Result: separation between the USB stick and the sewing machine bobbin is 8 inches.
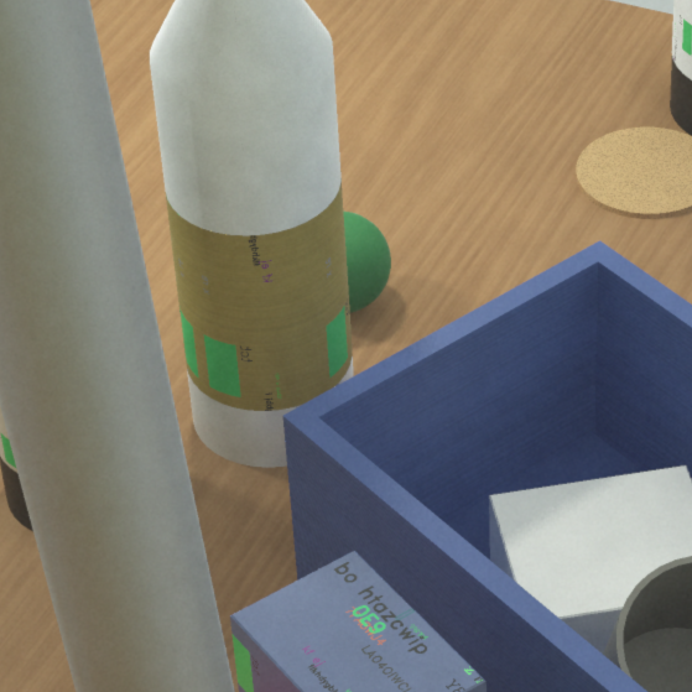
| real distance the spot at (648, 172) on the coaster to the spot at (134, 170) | 12.1 inches |
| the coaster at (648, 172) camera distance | 60.8 inches |
